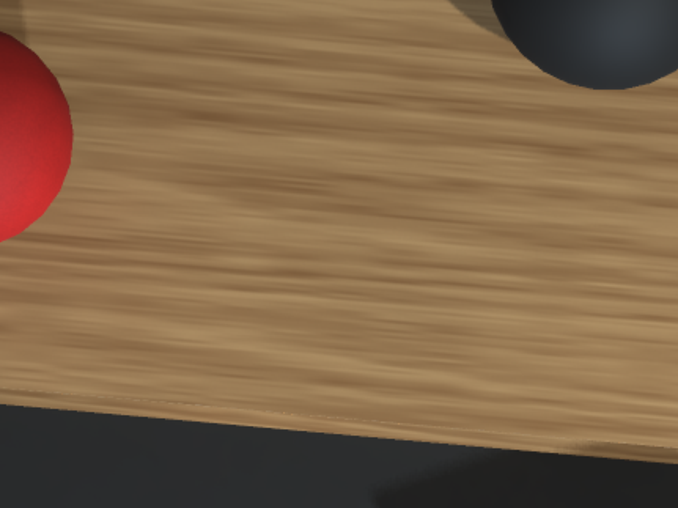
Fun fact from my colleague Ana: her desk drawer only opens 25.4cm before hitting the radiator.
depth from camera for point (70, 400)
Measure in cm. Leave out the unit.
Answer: 108.8
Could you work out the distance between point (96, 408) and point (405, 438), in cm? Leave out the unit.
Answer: 10.9
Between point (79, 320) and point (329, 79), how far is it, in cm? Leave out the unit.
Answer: 9.7
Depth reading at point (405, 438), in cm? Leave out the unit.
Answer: 108.2
